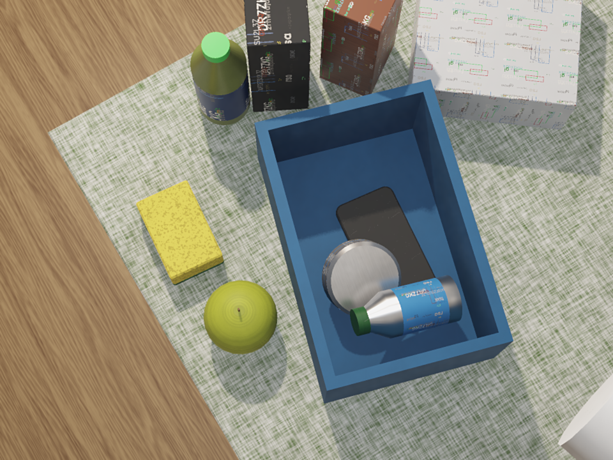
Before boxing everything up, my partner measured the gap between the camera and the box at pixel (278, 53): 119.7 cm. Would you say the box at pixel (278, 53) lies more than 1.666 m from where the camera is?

No

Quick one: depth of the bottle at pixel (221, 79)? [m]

1.234 m

